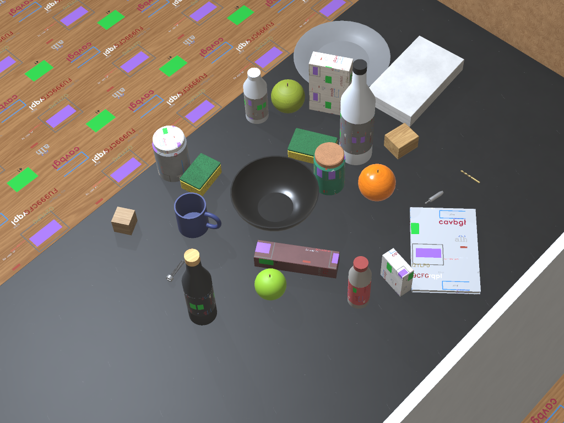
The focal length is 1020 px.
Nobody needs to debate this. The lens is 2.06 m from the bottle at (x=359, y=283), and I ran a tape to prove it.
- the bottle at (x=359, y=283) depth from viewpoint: 2.06 m.
